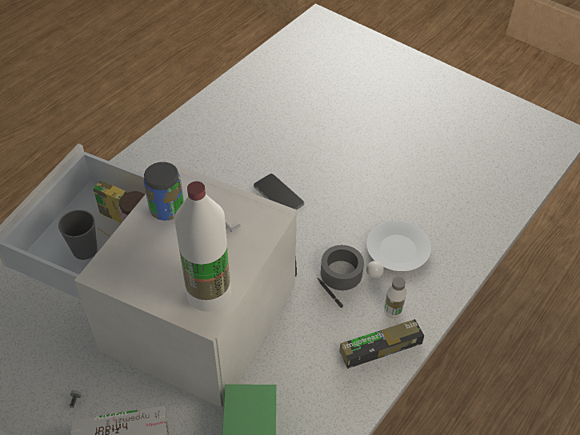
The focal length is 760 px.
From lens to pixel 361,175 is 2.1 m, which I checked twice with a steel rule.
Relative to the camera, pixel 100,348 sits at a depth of 1.7 m.
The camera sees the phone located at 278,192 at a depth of 2 m.
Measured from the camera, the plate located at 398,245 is 1.9 m away.
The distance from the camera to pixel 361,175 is 2.1 m.
